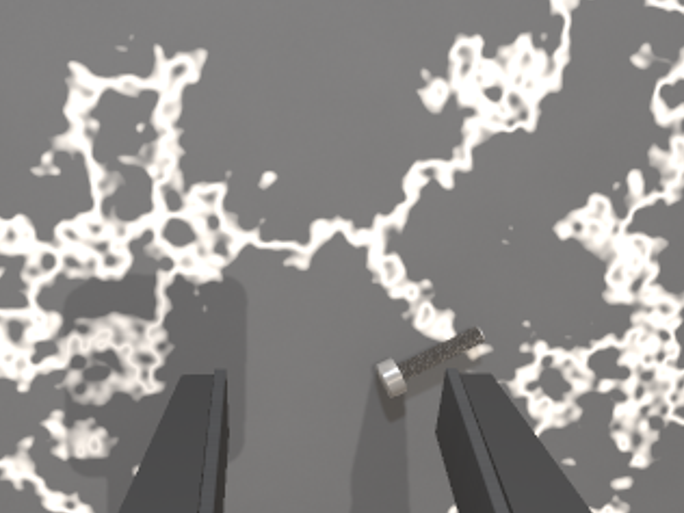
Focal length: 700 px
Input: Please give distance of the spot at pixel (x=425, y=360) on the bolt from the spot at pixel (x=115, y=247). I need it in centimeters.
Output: 6.7 centimetres
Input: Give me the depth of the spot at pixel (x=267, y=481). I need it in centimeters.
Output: 14.9 centimetres
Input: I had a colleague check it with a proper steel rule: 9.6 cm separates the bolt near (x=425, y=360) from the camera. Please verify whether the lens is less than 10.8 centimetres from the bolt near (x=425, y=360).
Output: yes
